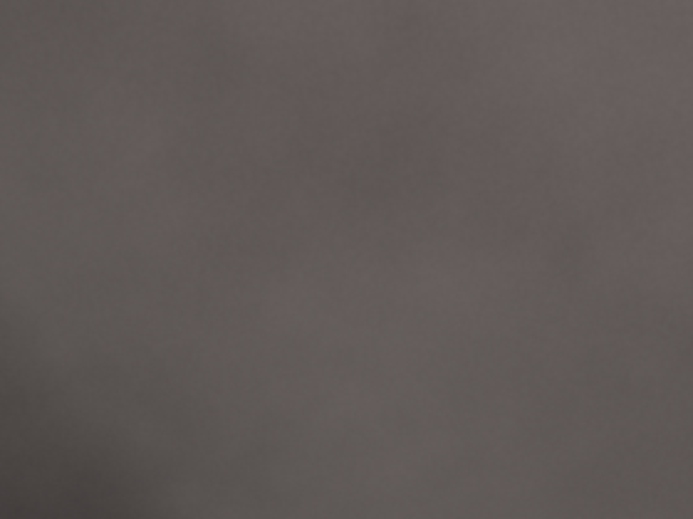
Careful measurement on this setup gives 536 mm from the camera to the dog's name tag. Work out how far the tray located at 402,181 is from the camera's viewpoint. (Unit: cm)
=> 13.2 cm or so.
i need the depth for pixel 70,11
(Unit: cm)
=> Depth: 12.5 cm.
